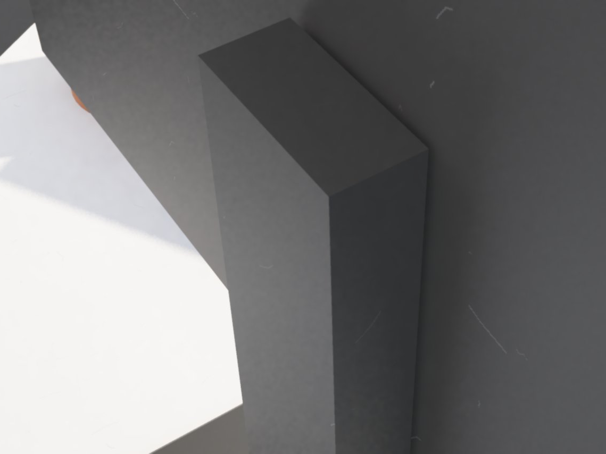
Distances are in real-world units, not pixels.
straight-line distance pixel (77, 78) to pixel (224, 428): 17 cm
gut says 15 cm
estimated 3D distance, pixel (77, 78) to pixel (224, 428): 17 cm
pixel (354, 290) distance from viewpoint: 26 cm
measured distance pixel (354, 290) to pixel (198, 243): 18 cm
